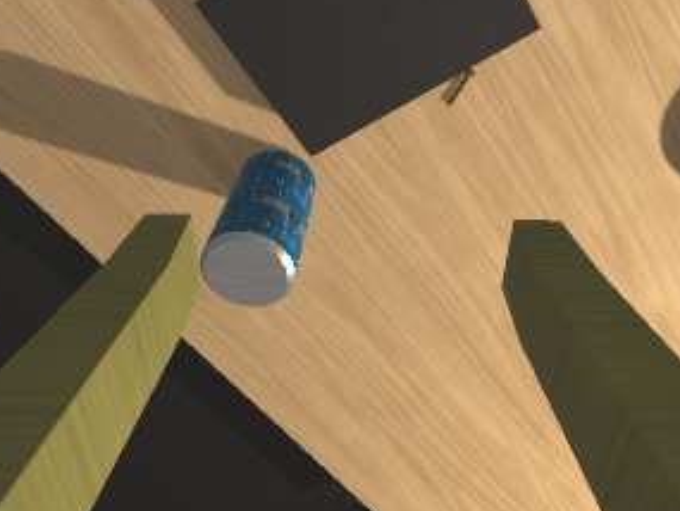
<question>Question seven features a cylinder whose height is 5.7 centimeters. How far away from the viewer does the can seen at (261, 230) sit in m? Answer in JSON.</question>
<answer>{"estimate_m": 0.38}</answer>
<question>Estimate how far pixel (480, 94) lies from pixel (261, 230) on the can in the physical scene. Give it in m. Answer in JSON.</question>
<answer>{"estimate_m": 0.196}</answer>
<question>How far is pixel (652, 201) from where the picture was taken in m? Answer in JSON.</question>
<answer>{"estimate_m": 0.467}</answer>
